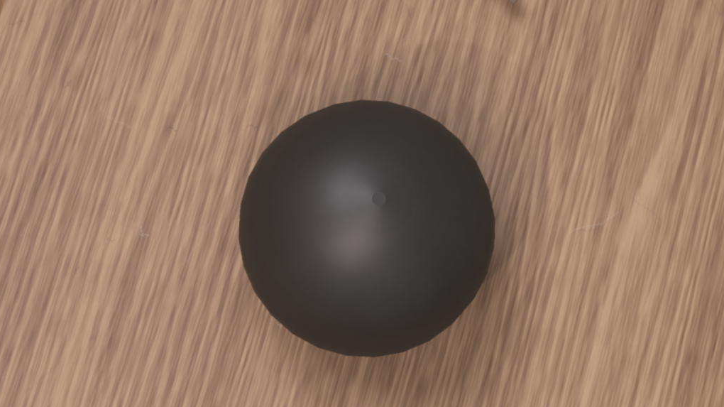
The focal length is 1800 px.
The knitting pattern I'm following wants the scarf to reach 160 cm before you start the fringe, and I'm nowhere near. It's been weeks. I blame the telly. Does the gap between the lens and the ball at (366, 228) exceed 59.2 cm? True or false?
false
